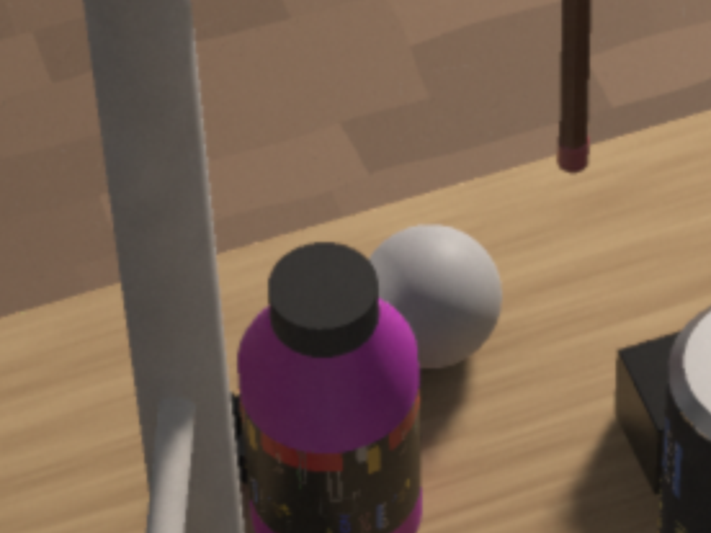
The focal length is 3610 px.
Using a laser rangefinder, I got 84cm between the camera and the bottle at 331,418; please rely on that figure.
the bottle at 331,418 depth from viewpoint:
84cm
